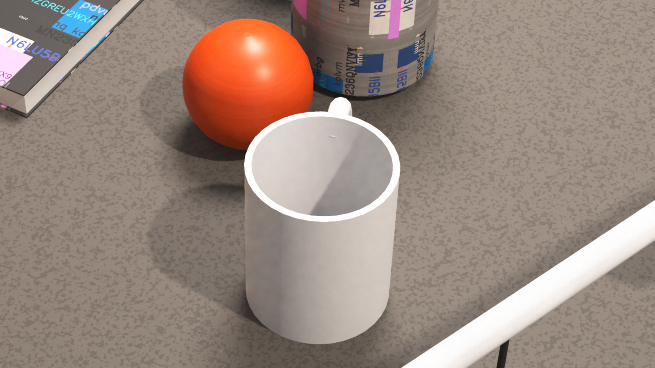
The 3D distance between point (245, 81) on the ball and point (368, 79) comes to 9 centimetres.
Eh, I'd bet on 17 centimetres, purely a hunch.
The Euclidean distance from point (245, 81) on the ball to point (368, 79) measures 9 centimetres.
